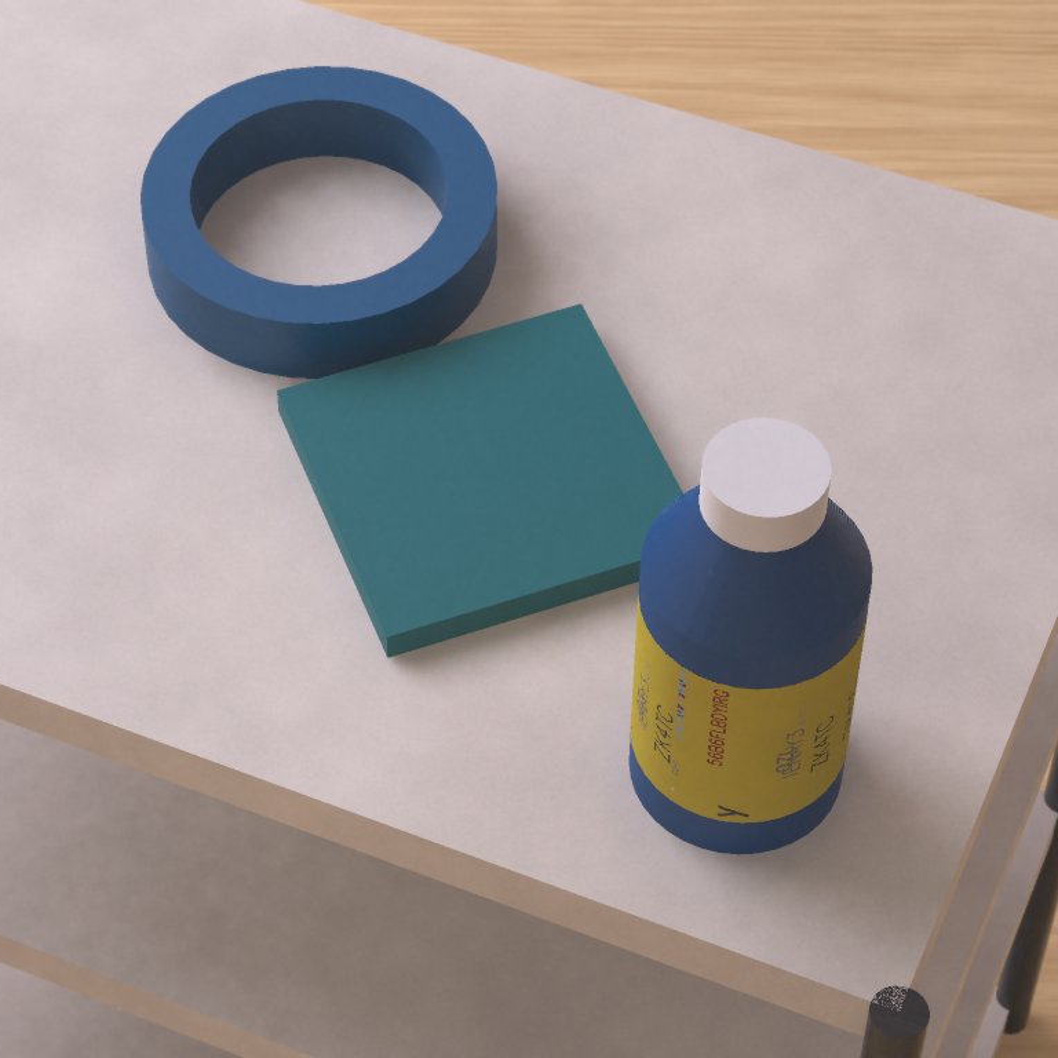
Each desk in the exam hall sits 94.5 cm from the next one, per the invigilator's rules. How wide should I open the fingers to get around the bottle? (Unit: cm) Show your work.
Depth: about 77.6 cm
Edge pixels: (637, 627), (862, 643)
Apparent span = sqrt((862 - 637)^2 + (643 - 627)^2) = 226 px
Focal length: about 3210 px
Physical span = depth * apparent span / focal length = 77.6 * 226 / 3210 = 5.5 cm
